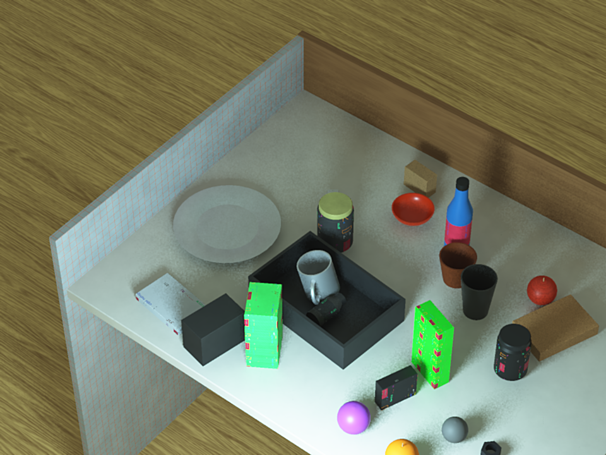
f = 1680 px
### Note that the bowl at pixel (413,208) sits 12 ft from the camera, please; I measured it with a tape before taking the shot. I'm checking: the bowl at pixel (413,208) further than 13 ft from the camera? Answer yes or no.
no

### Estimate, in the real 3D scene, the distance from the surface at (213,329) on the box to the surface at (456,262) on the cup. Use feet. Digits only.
2

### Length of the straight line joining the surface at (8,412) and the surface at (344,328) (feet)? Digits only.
4

